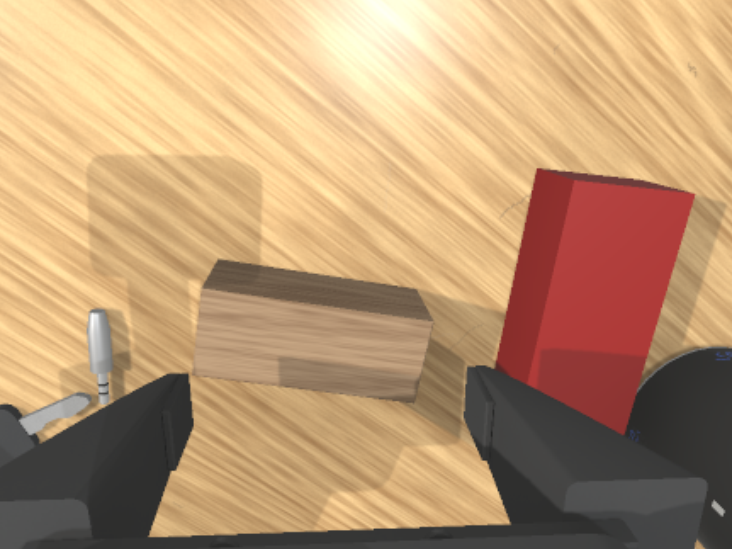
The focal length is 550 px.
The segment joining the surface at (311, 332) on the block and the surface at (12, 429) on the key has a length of 12.6 centimeters.
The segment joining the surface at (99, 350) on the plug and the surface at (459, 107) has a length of 15.2 centimeters.
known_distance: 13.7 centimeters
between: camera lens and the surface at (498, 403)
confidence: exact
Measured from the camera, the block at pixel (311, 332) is 18.1 centimeters away.
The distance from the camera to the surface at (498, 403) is 13.7 centimeters.
